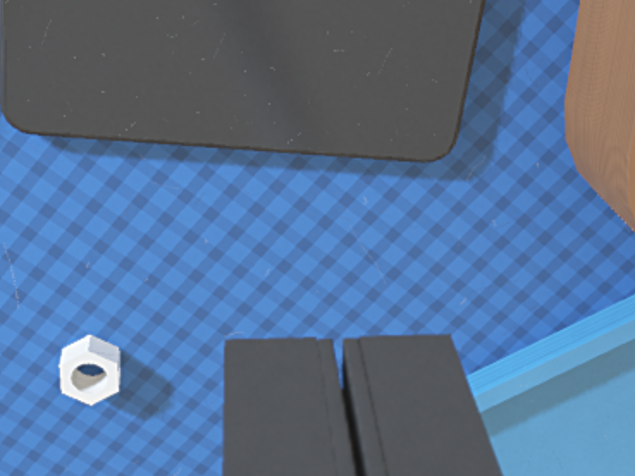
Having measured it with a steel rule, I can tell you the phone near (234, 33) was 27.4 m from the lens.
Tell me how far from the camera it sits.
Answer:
That 27.4 m doesn't fit this picture. I'd estimate 27.4 cm.
